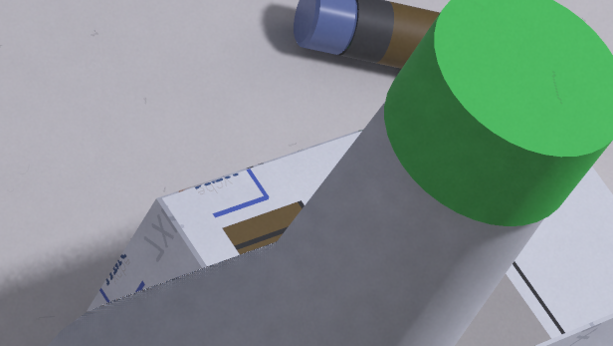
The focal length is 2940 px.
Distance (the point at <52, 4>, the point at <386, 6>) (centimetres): 9.5
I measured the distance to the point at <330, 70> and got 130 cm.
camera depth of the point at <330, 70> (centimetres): 130
